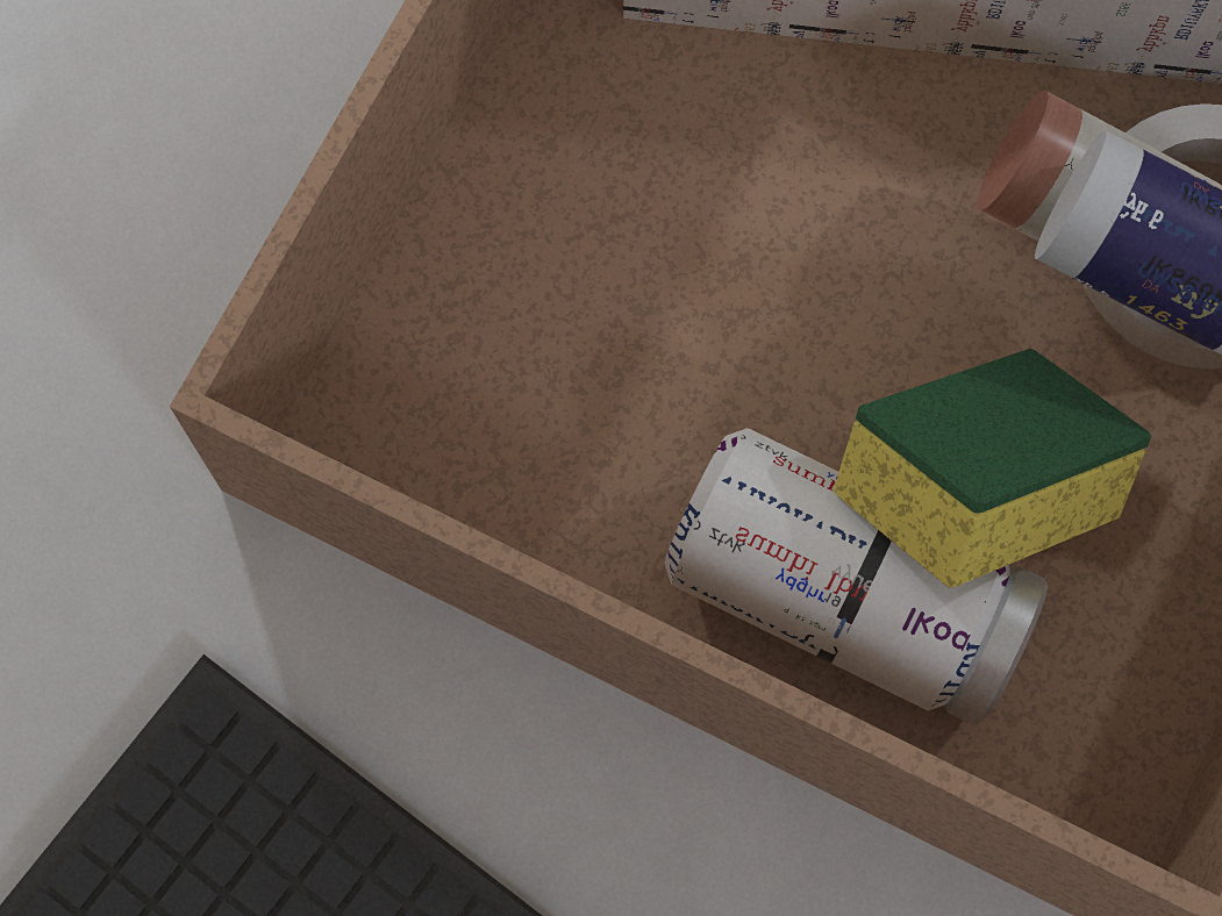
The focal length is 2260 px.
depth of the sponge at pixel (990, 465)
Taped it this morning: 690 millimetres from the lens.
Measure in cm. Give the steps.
Distance ≈ 69.0 cm (your figure)
No estimate is needed, so the answer is 69.0 cm.
